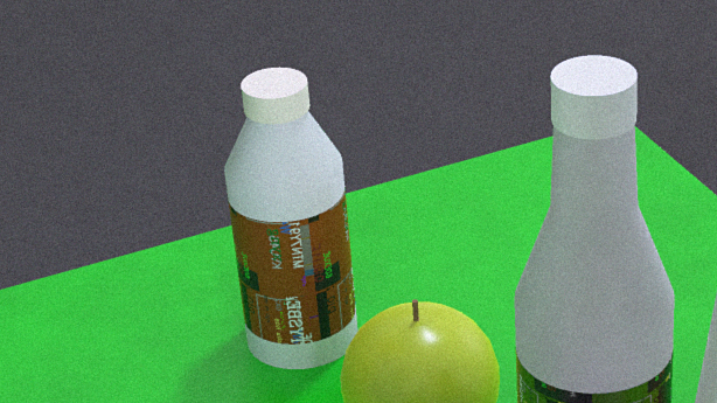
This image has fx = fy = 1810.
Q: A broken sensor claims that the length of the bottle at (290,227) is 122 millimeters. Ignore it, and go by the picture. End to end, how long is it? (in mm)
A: 147 millimeters
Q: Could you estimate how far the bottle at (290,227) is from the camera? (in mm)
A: 833 millimeters
